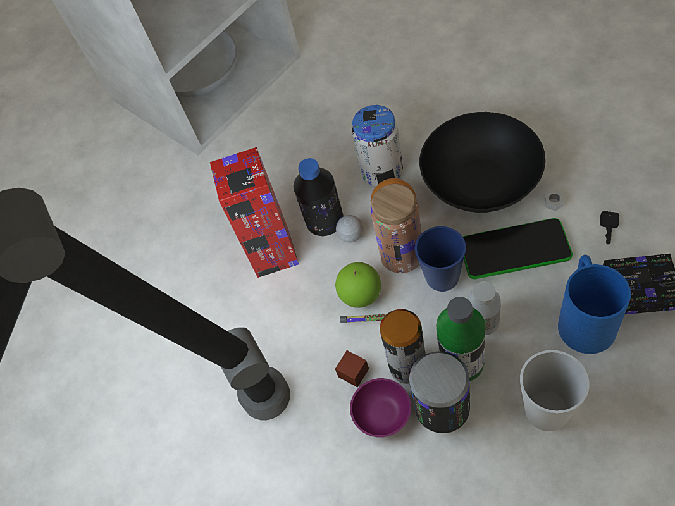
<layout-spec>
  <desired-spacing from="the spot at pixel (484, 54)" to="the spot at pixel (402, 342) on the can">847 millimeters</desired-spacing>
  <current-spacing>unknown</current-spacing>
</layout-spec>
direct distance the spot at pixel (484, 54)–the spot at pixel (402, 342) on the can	642 millimeters.
